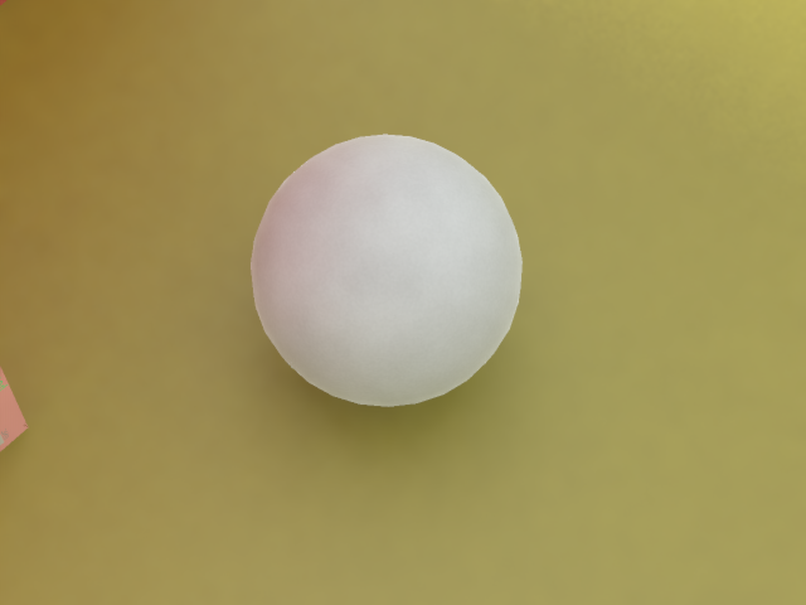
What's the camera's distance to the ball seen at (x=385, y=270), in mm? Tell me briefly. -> 418mm.
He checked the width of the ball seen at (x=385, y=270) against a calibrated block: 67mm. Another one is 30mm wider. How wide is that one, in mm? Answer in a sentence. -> Going by the figure you gave, it's 97mm.
